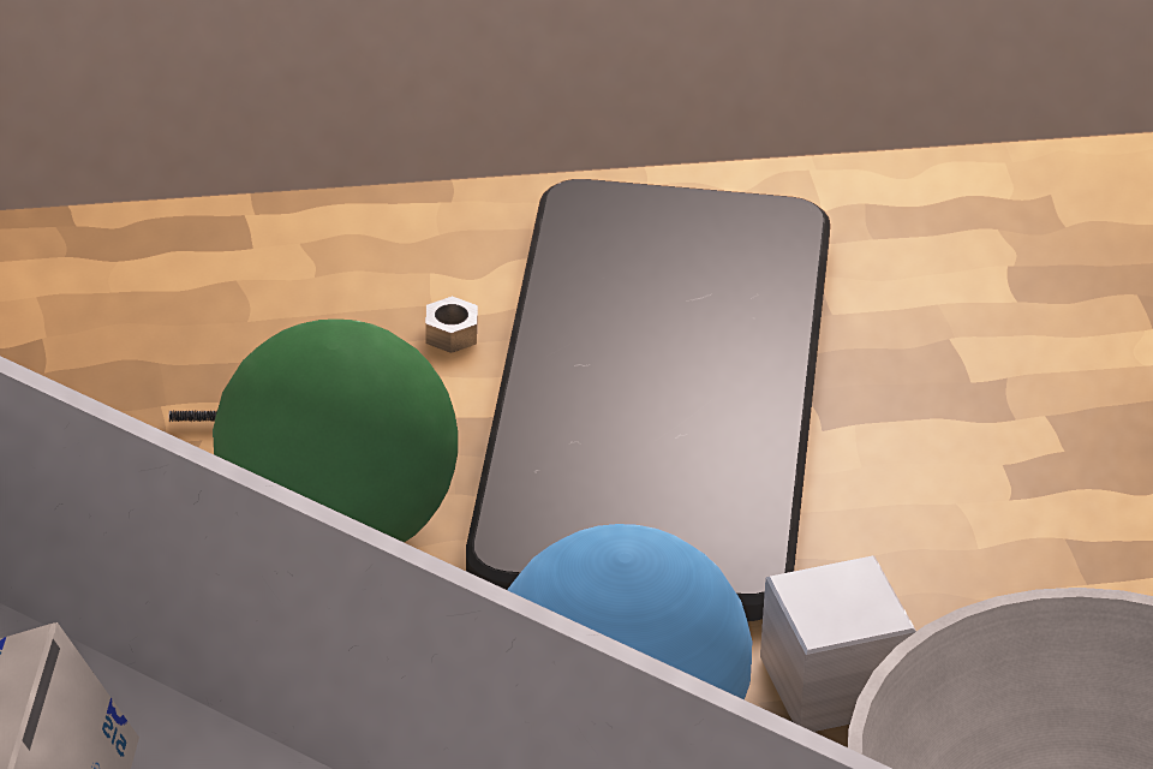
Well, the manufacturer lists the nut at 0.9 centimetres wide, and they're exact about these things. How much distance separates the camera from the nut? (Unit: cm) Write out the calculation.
Physical span = 0.9 cm (from the question)
Opposite edges: (426, 325), (476, 325)
Apparent span = 476 - 426 = 50 px
Focal length: about 3570 px
Depth = focal length * physical span / apparent span = 3570 * 0.9 / 50 = 64.3 cm
